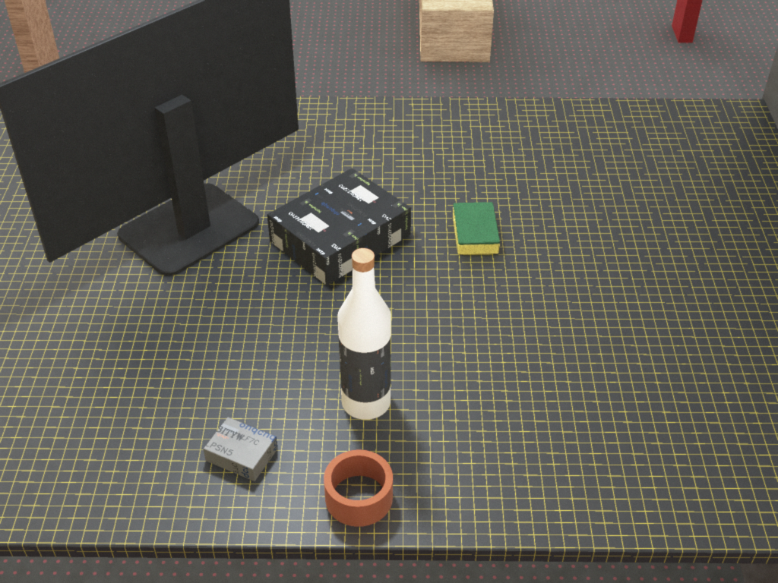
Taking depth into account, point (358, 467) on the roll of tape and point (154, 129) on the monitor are 0.7 m apart.
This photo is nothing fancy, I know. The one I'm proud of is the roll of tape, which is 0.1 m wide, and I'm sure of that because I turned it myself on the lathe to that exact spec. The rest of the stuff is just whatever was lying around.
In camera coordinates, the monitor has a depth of 1.8 m.
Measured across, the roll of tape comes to 0.1 m.
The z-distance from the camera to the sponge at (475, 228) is 2 m.
